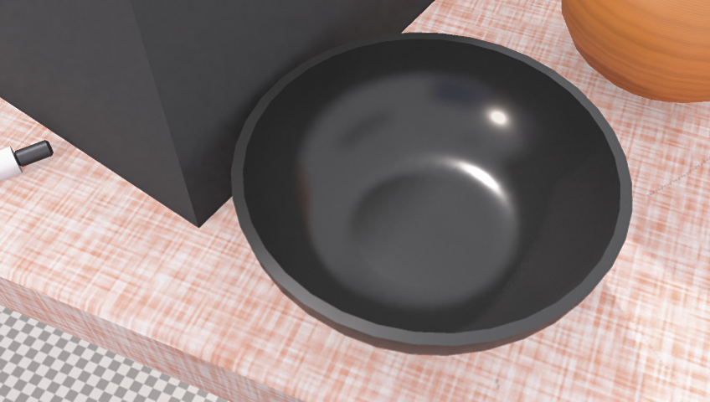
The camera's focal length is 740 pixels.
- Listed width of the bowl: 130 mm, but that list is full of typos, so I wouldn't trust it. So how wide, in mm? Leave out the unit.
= 101
